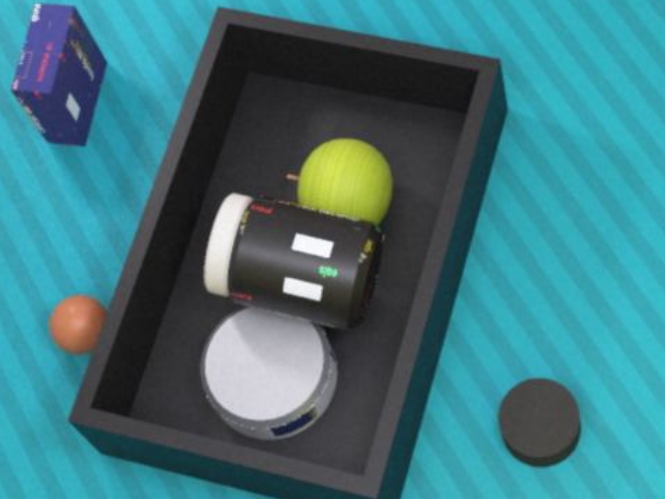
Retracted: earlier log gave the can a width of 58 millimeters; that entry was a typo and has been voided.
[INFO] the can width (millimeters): 88
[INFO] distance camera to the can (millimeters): 1130
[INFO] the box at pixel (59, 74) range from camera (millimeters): 1204
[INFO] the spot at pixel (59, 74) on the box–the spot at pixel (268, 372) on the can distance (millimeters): 252
